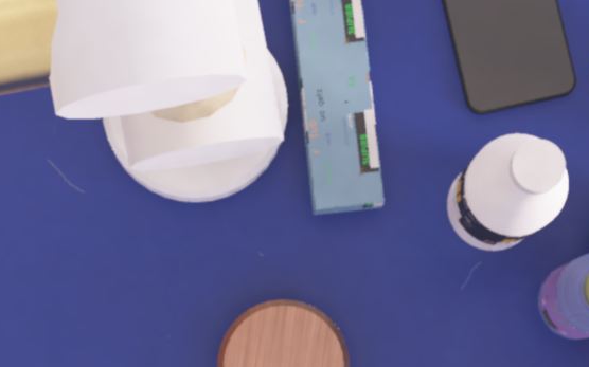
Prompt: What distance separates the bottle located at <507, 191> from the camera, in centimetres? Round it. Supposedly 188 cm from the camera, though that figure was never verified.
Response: Roughly 136 cm

